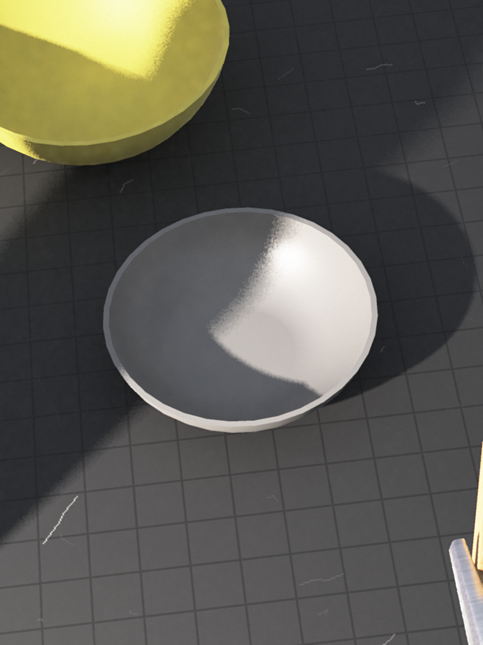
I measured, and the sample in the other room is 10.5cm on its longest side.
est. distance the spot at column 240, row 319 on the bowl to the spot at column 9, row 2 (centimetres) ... 25.8
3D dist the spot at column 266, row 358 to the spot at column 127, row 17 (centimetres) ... 26
